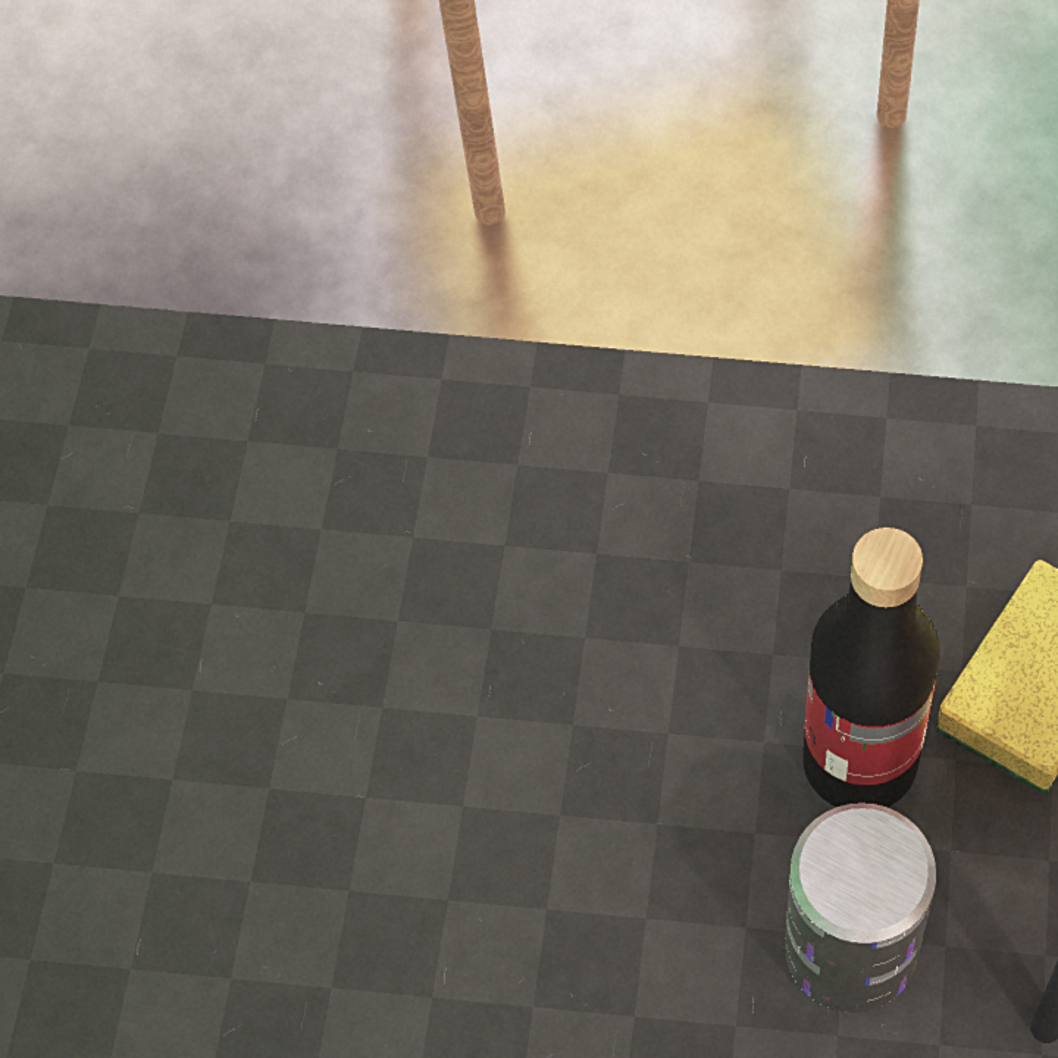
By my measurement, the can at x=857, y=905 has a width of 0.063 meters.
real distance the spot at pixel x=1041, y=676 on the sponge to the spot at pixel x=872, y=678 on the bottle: 0.167 meters
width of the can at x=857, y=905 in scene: 0.063 meters
